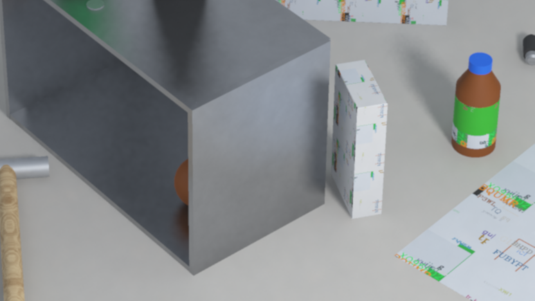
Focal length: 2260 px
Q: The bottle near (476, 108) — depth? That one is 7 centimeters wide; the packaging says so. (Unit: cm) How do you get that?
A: Physical size ≈ 7.0 cm, as given
Edge pixels: (455, 103), (498, 106)
Size in the image = sqrt((498 - 455)^2 + (106 - 103)^2) = 43 px
Depth = focal length * physical size / size in the image = 2260 * 7.0 / 43 = 367.9 cm
